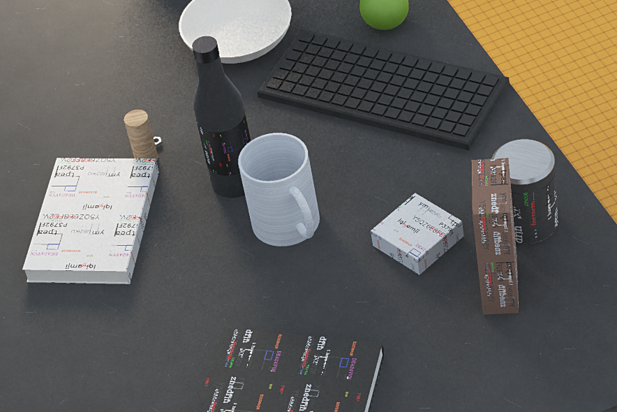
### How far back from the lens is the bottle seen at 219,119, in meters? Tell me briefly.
The distance between the lens and the bottle seen at 219,119 is 2.45m.

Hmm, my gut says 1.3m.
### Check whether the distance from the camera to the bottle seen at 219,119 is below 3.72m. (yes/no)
Yes

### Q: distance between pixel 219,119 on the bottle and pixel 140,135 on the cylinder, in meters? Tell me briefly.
Pixel 219,119 on the bottle and pixel 140,135 on the cylinder are 0.16m apart.

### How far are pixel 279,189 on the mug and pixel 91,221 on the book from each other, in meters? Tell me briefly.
The straight-line distance between pixel 279,189 on the mug and pixel 91,221 on the book is 0.26m.

